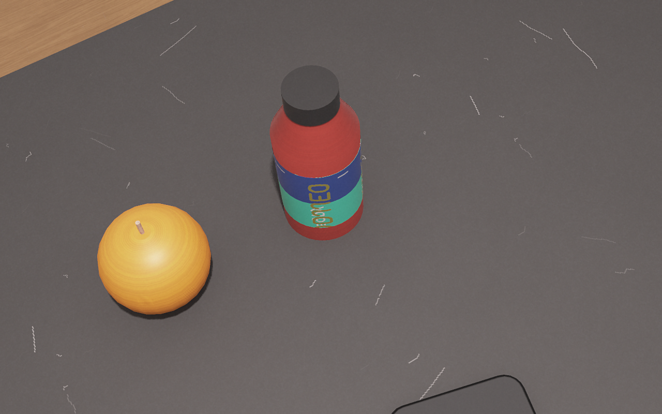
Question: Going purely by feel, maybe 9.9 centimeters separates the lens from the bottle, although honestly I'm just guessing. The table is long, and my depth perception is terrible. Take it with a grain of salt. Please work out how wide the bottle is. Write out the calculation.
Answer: Distance from the camera ≈ 45.3 cm
Edge pixels: (273, 155), (360, 150)
Size in pixels = sqrt((360 - 273)^2 + (155 - 150)^2) = 87 px
Focal length ≈ 830 px
Actual size = distance from the camera * size in pixels / focal length = 45.3 * 87 / 830 = 4.7 cm
